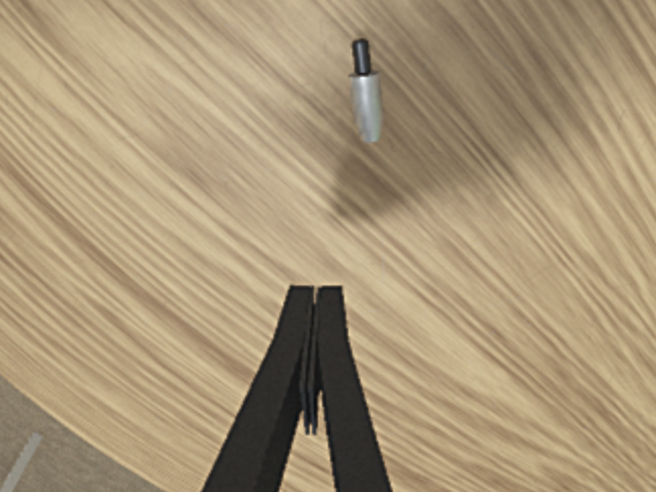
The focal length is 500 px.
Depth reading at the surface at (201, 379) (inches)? About 9.5 inches
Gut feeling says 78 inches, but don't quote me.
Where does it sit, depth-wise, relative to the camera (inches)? About 9.5 inches
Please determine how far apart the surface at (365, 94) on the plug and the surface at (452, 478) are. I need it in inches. About 9.2 inches
